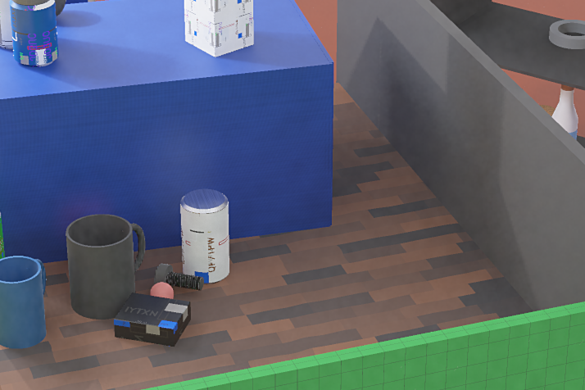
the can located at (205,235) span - 0.4 ft
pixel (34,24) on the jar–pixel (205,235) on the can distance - 1.2 ft
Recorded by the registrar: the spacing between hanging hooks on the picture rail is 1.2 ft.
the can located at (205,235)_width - 0.2 ft
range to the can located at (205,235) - 8.2 ft
